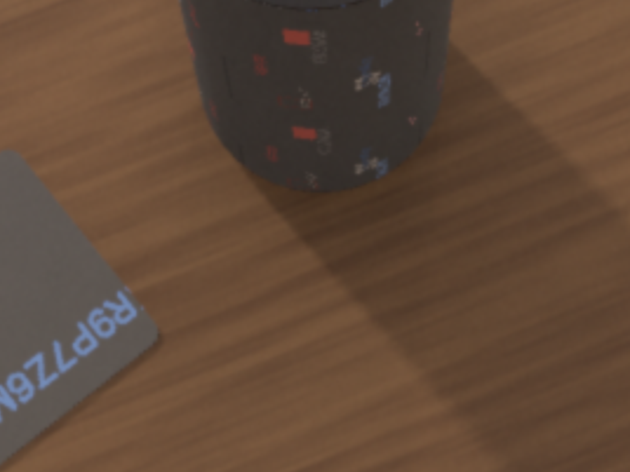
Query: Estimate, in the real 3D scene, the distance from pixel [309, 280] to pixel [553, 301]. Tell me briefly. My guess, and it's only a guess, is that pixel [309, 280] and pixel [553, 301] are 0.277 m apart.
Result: I get 0.052 m.
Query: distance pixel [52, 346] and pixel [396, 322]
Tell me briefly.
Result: approx 0.073 m
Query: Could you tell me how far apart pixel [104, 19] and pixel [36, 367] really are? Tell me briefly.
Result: About 0.078 m, straight-line.
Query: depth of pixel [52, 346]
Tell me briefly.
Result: Pixel [52, 346] sits about 0.526 m away.
